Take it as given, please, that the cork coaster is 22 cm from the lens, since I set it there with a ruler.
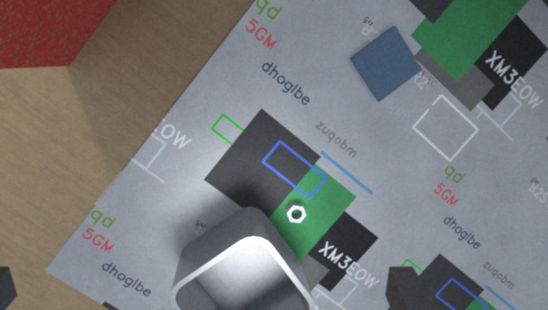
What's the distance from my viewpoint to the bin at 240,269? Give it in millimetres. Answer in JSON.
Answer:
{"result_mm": 455}
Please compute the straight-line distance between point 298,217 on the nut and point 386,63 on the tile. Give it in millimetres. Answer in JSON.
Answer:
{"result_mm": 191}
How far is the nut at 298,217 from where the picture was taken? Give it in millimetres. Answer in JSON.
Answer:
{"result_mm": 444}
